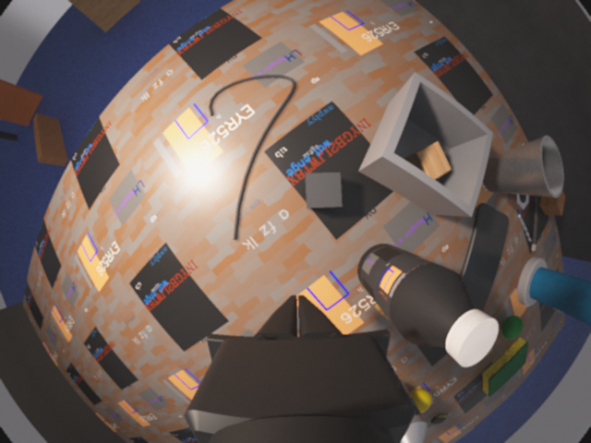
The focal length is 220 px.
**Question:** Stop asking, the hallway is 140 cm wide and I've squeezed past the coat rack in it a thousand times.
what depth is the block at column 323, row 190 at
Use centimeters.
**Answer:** 20.5 cm

